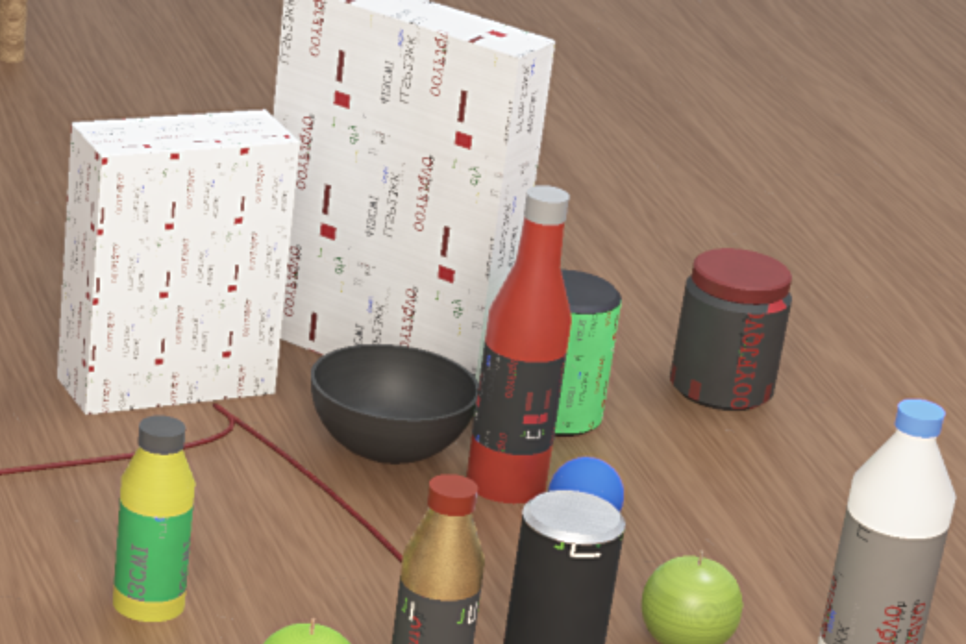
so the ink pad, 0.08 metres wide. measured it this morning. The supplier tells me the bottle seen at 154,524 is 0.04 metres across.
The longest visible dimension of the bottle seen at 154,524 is 0.12 metres.
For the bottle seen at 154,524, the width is 0.04 metres.
